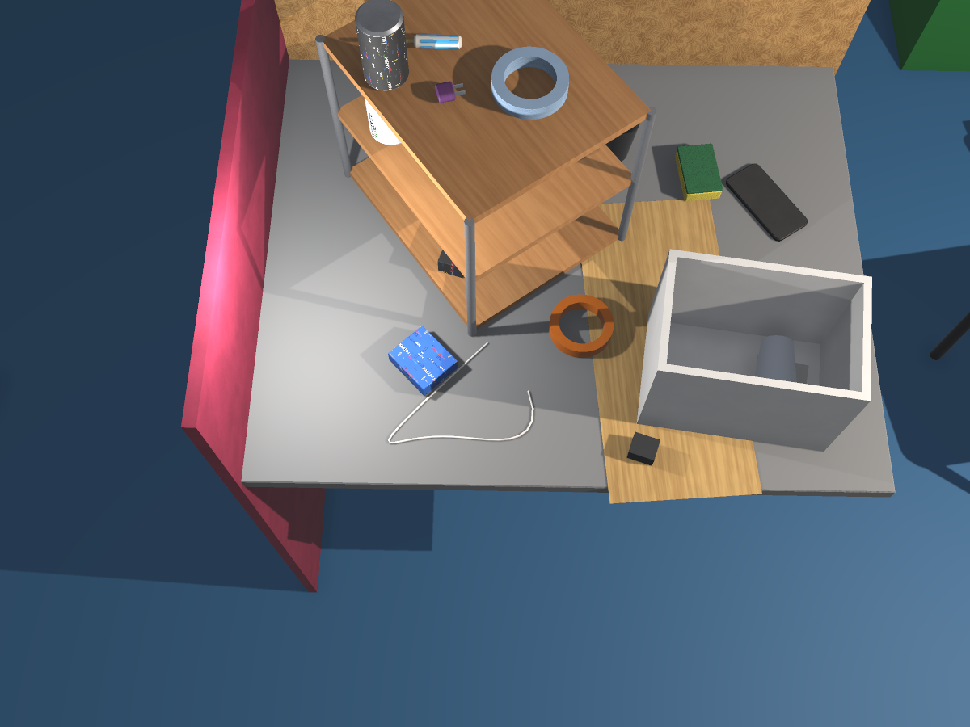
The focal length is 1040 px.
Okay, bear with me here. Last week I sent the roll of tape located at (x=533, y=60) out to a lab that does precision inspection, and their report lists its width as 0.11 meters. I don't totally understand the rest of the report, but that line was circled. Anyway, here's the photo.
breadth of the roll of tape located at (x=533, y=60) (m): 0.11
